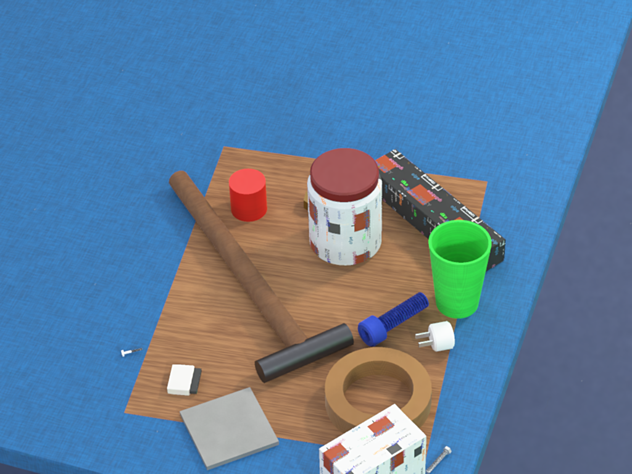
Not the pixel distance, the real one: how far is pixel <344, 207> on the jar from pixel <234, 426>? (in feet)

0.9 ft

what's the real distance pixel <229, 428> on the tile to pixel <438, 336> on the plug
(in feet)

0.8 ft

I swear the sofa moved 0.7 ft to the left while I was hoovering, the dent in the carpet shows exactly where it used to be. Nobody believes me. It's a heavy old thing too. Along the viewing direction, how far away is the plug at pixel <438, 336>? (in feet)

6.6 ft

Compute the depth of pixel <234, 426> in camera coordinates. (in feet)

6.4 ft

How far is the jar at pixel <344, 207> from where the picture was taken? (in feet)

6.7 ft

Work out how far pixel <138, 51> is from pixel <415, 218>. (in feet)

1.6 ft

